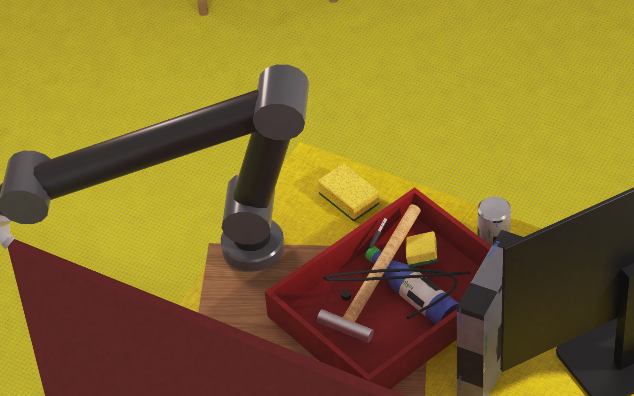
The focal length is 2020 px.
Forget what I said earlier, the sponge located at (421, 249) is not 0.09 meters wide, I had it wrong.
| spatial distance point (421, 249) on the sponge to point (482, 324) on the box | 0.37 meters |
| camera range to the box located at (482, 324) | 3.62 meters |
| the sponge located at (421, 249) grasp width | 0.06 meters |
